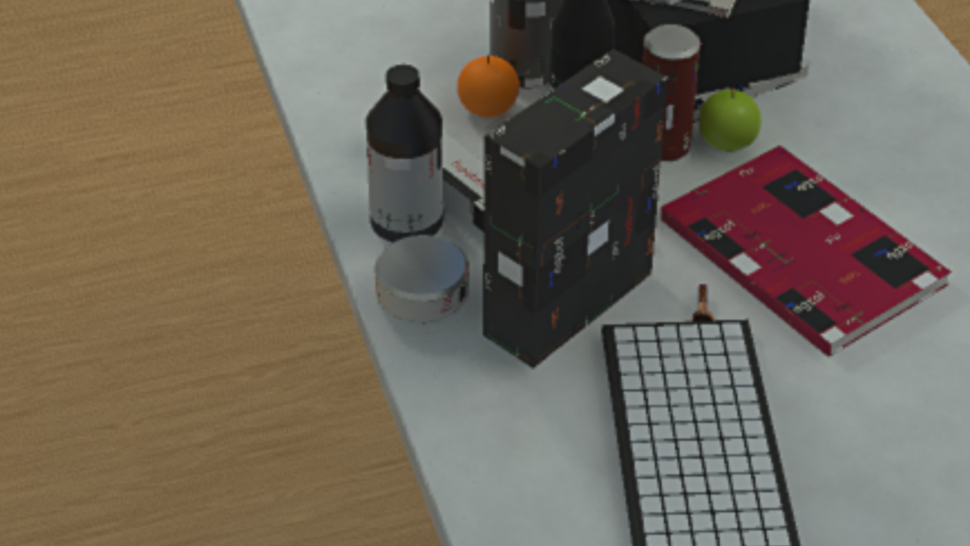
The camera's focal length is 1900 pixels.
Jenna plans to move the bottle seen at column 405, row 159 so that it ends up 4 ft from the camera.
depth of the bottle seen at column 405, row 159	6 ft
